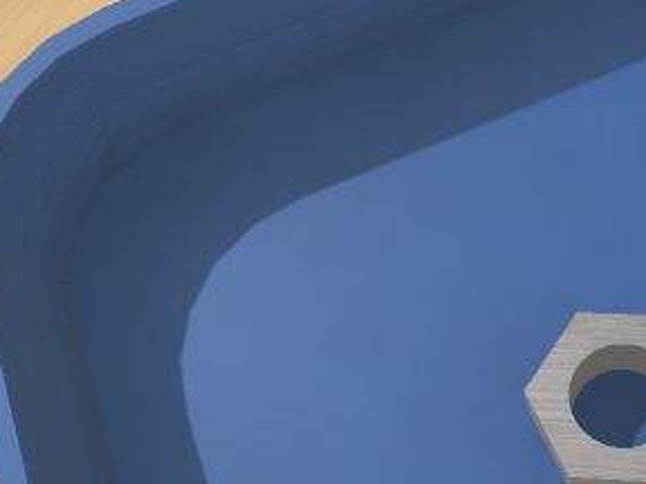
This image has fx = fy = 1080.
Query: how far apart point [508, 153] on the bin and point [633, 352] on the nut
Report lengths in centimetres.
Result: 7 cm
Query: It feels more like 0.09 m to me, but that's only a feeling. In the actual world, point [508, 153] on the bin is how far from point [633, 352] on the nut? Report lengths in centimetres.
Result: 7 cm
